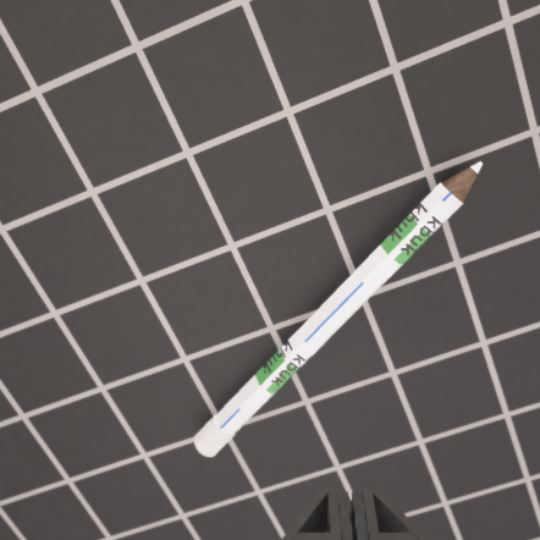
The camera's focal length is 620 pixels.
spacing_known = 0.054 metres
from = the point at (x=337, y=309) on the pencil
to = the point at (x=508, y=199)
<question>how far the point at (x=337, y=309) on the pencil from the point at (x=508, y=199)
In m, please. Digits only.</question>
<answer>0.054</answer>
